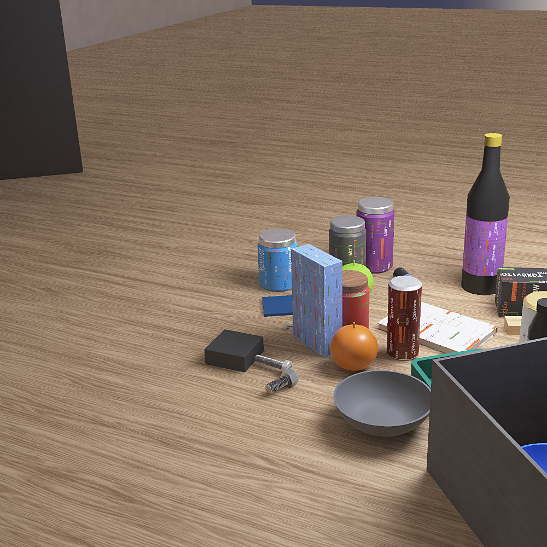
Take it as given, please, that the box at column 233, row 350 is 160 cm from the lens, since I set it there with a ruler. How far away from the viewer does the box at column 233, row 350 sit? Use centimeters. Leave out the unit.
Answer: 160
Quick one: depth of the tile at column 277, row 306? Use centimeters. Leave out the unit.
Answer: 183.7
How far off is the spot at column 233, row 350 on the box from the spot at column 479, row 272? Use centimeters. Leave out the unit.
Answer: 62.6
